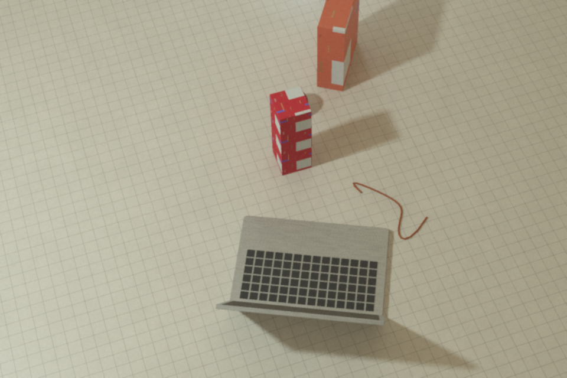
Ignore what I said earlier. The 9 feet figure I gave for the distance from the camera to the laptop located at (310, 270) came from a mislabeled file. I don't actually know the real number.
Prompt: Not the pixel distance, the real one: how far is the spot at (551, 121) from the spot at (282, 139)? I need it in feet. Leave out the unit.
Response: 2

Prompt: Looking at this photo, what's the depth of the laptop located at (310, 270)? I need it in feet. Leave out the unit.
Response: 6.8

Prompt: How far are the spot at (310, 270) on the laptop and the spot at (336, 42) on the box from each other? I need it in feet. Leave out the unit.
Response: 1.6

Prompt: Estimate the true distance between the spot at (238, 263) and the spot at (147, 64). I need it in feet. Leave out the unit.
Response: 1.9

